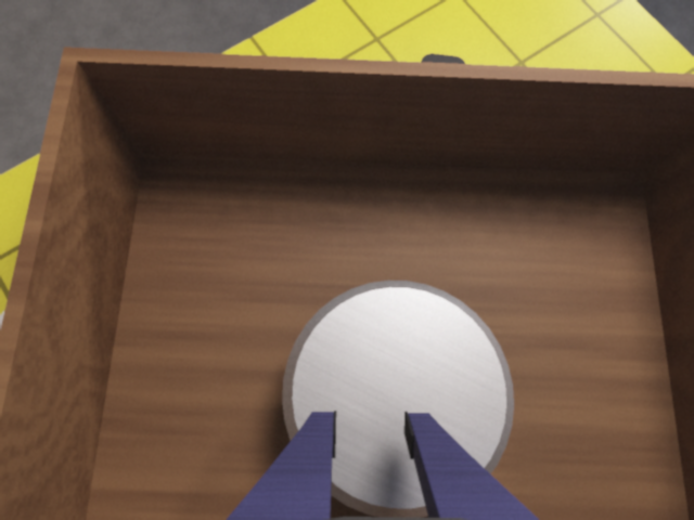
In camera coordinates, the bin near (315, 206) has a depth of 24.7 centimeters.
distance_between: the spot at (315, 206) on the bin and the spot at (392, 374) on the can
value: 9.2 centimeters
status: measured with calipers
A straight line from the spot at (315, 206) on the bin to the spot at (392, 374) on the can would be 9.2 centimeters long.
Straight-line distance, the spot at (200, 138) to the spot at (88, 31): 130.7 centimeters.
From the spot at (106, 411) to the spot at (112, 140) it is 11.2 centimeters.
